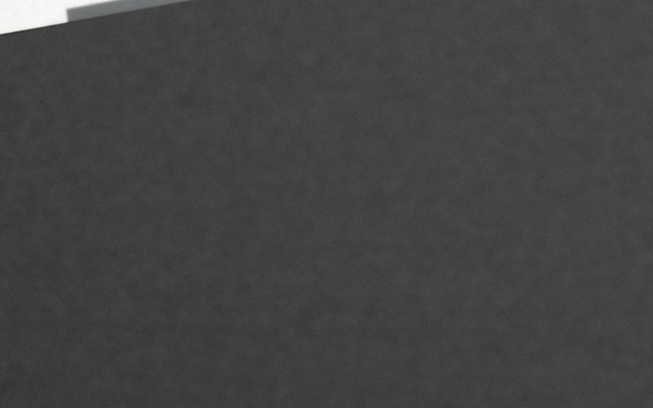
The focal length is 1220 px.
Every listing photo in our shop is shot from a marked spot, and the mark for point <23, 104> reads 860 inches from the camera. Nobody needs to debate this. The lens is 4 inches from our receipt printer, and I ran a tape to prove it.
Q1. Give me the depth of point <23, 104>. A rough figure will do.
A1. About 7 inches, going by the photo. Is 860 inches a typo?

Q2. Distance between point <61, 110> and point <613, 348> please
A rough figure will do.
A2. I'd say 4 inches.

